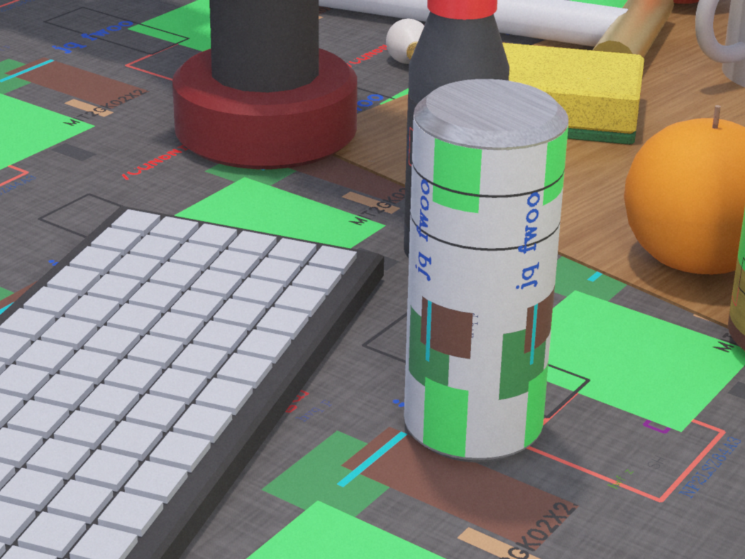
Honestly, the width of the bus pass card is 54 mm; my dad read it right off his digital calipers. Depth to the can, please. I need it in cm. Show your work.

Actual size ≈ 5.2 cm
Edge pixels: (409, 266), (555, 275)
Size in the image = sqrt((555 - 409)^2 + (275 - 266)^2) = 146 px
Focal length ≈ 1590 px
Depth = focal length * actual size / size in the image = 1590 * 5.2 / 146 = 56.6 cm
